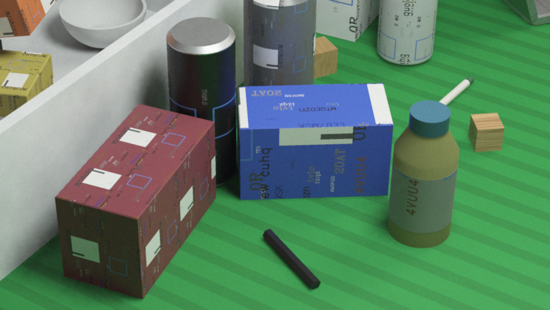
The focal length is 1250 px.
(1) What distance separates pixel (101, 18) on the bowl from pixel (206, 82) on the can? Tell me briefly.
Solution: 30.2 centimeters
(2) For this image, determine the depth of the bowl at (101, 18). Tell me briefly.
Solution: That's 122.5 centimeters.
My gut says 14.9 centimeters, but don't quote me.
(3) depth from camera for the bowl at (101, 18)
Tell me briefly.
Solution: Approximately 122.5 centimeters.
